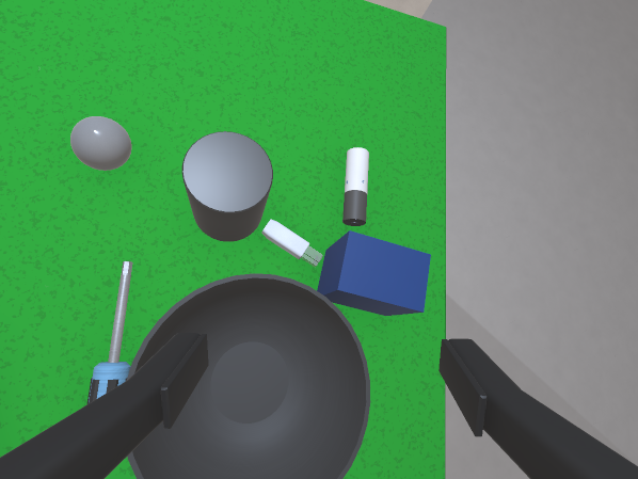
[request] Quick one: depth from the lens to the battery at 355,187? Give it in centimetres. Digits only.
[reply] 31.6
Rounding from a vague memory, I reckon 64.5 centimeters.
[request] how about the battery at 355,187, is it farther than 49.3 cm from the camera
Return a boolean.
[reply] False
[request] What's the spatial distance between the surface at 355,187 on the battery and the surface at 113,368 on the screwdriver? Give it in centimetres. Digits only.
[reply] 23
